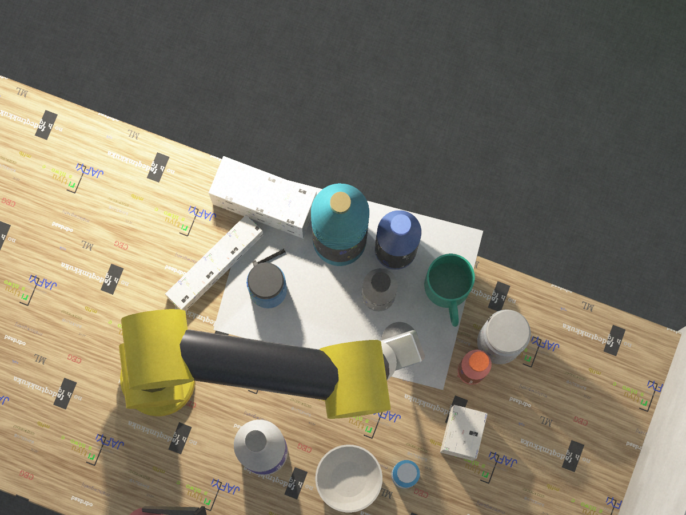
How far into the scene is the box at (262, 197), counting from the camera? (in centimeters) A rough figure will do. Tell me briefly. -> It's roughly 266 centimeters from the lens.
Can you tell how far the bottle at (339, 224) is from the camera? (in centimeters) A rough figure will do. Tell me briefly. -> That's 247 centimeters.
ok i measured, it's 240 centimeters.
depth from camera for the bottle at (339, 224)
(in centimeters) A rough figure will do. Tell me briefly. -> You said it's 240 centimeters.
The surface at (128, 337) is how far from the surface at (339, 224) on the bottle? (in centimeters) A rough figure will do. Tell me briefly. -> Straight line: 36 centimeters.
